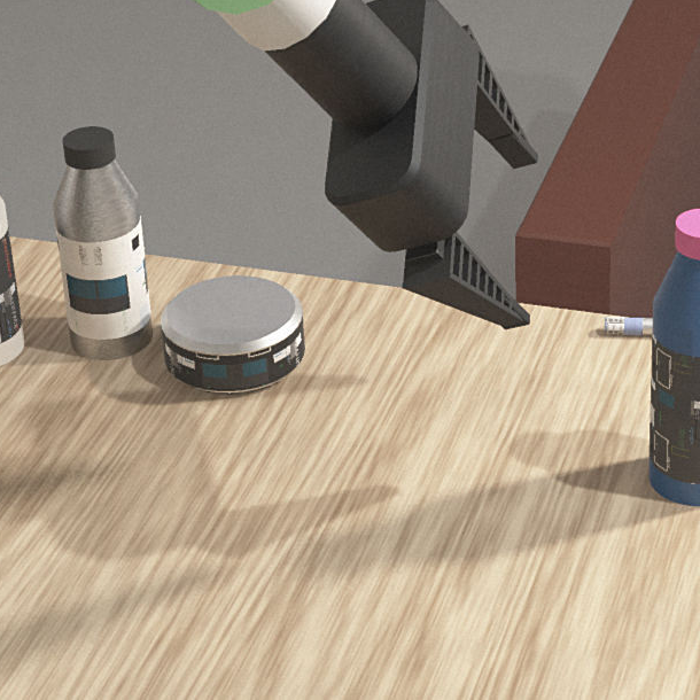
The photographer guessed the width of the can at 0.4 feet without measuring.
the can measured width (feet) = 0.3
